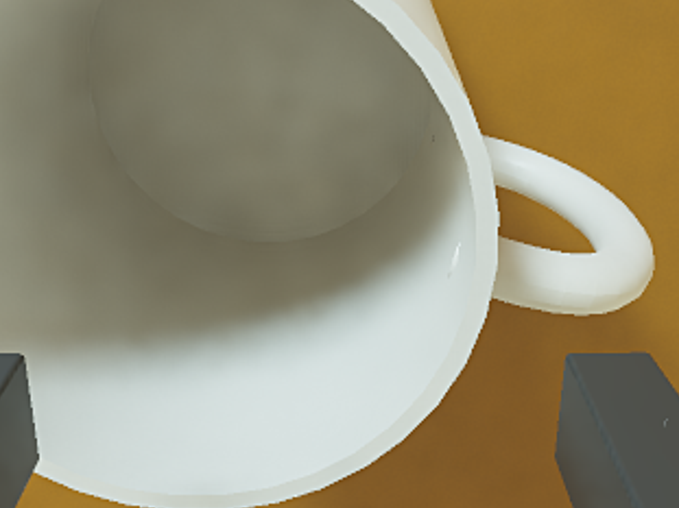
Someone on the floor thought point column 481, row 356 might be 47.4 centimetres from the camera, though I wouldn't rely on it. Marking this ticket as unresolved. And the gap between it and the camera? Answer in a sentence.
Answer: It's about 25.1 centimetres away.
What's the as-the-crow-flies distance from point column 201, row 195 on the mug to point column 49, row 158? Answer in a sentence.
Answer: They're about 4.7 centimetres apart.
